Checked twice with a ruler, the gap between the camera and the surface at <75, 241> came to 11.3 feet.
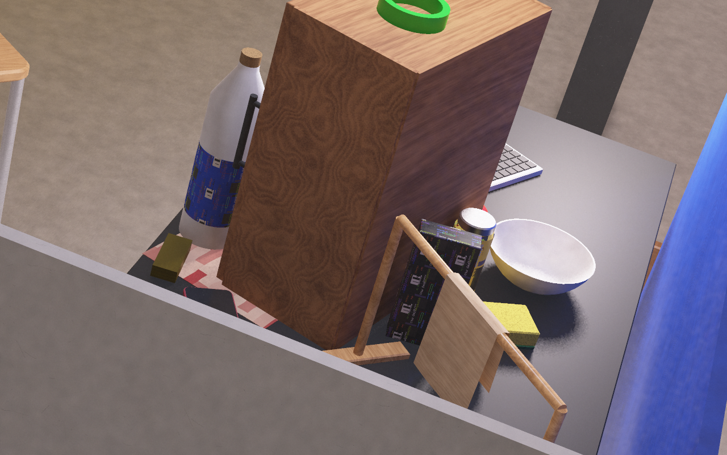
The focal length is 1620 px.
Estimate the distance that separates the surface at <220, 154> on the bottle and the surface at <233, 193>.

0.2 feet

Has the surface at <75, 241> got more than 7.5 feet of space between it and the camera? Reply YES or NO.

YES

